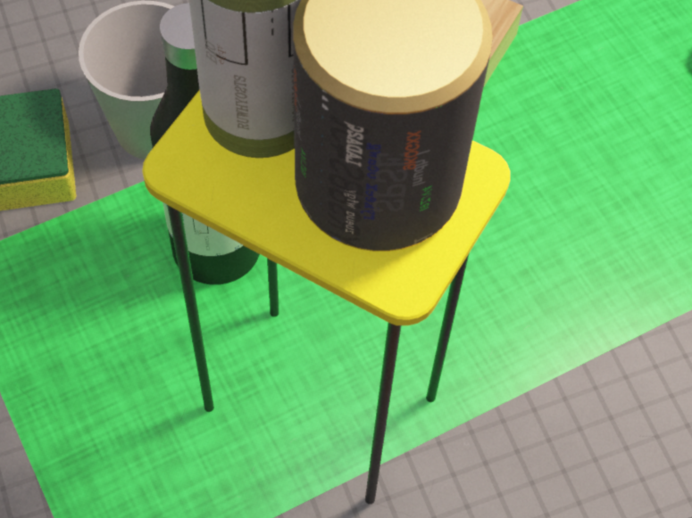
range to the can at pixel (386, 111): 45.4 cm
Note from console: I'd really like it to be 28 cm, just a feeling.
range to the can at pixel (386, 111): 45.4 cm
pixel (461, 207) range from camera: 56 cm
